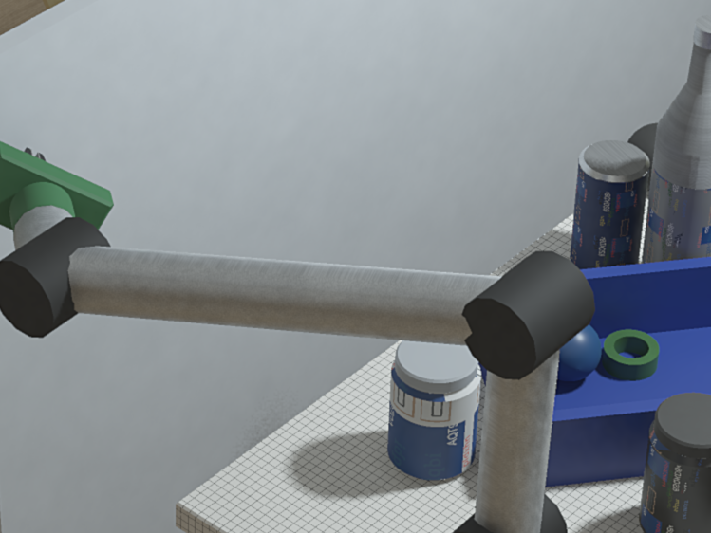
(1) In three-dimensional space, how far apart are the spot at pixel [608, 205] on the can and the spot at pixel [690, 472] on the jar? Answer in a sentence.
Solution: They're about 0.37 m apart.
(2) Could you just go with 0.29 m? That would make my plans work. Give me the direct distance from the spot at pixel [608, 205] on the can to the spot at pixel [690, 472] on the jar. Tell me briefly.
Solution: Somewhere around 0.37 m.
